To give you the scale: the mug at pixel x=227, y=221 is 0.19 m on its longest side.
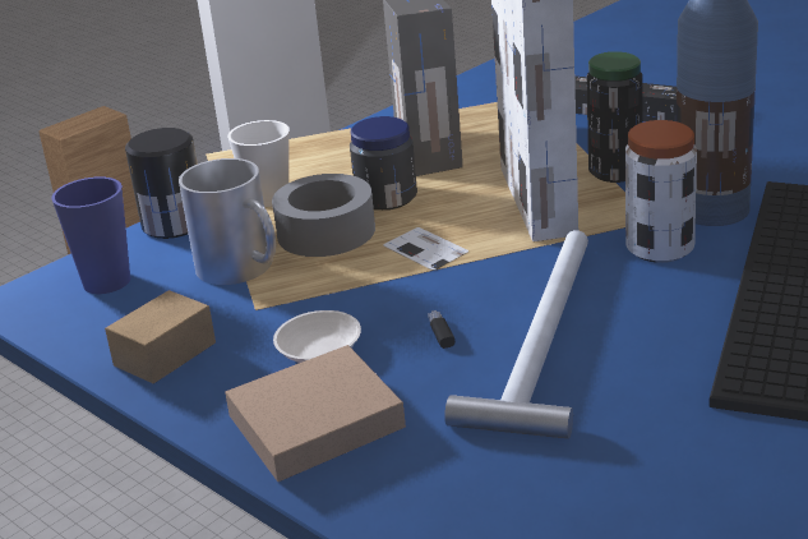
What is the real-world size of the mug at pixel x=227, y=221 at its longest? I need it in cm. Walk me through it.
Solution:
Actual size ~ 19.0 cm (from the question)
So the length is 19.0 cm.
